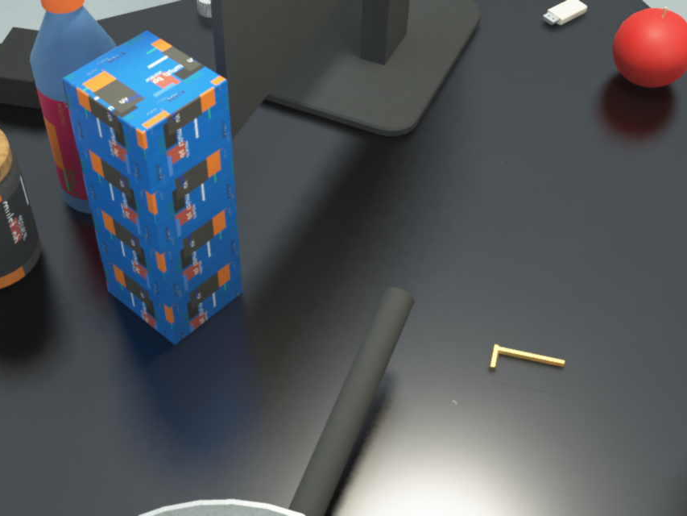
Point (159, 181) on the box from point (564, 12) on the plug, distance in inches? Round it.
22 inches
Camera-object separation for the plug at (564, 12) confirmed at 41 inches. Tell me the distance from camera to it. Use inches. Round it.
41 inches
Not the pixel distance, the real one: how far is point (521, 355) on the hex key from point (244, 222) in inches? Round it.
10 inches
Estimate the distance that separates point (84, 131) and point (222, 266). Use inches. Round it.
6 inches
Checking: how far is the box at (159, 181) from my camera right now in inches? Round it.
25 inches
